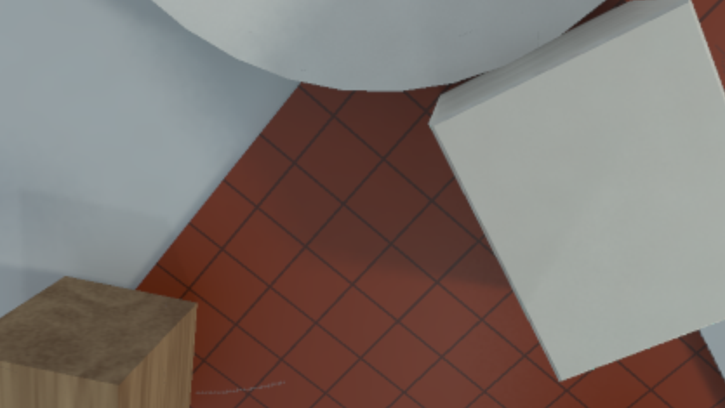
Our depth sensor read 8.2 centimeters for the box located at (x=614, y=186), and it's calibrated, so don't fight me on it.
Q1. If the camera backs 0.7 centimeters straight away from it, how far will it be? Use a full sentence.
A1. It works out to 8.9 centimeters.

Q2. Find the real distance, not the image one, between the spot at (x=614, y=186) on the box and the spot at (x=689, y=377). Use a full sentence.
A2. The vector from the spot at (x=614, y=186) on the box to the spot at (x=689, y=377) has a length of 7 centimeters.

